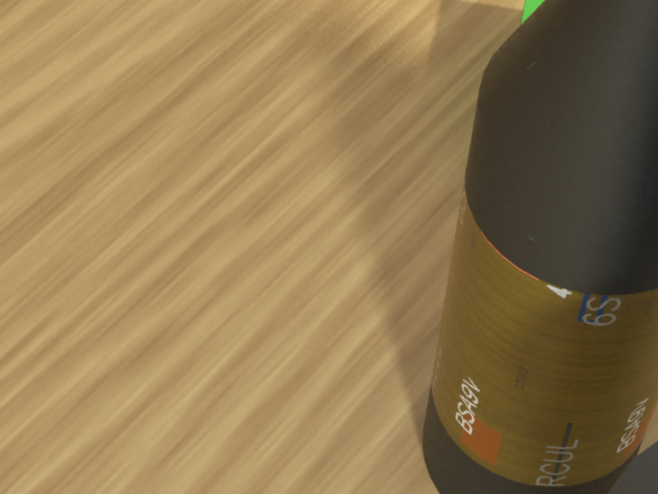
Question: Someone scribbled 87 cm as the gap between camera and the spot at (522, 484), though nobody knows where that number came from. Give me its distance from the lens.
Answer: 55.7 cm

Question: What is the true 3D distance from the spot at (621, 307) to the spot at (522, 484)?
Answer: 10.6 cm

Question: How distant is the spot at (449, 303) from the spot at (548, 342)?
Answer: 4.9 cm

